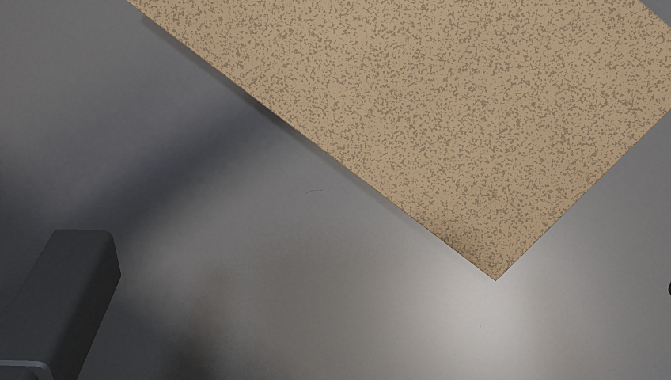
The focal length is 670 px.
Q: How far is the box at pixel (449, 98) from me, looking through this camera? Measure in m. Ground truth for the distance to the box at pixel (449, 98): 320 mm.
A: 0.32 m, as you mentioned.
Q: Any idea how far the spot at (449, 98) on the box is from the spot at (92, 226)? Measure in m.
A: Straight line: 0.274 m.
